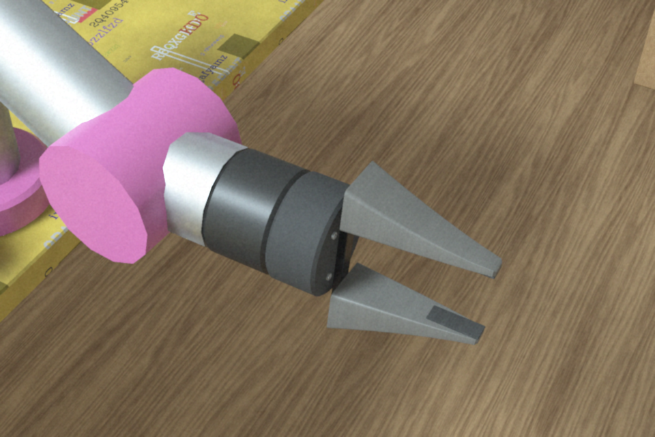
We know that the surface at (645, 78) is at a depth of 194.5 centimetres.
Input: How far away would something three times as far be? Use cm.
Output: 583.5 centimetres
